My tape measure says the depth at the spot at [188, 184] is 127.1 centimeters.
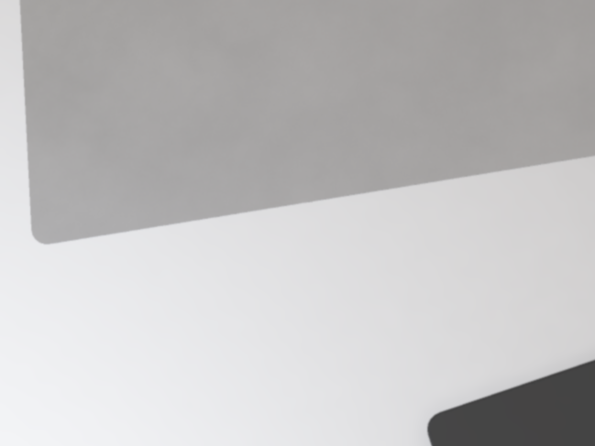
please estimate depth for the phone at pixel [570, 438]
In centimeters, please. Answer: 114.3
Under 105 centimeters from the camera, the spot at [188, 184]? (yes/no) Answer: No
